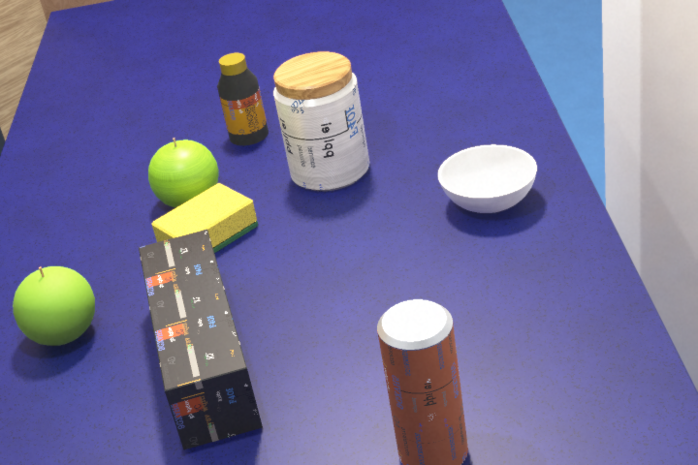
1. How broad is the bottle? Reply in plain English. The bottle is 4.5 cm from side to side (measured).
4.5 cm wide.
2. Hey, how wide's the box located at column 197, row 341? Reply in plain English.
6.6 cm
